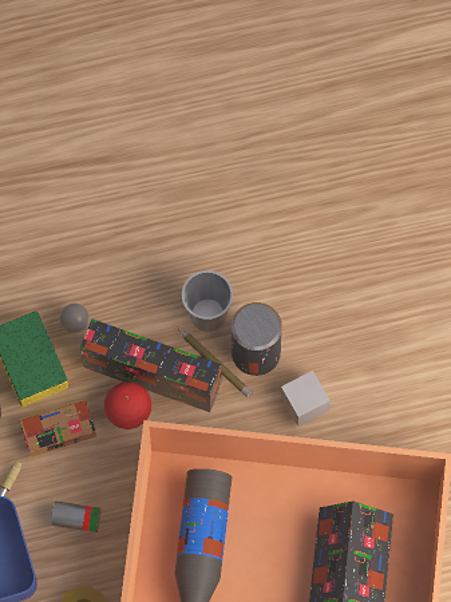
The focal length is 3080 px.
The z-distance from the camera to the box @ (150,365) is 4 metres.
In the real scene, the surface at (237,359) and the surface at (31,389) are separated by 0.3 metres, point to point.
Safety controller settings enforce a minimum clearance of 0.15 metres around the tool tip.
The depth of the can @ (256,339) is 4 metres.
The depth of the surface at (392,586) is 4 metres.
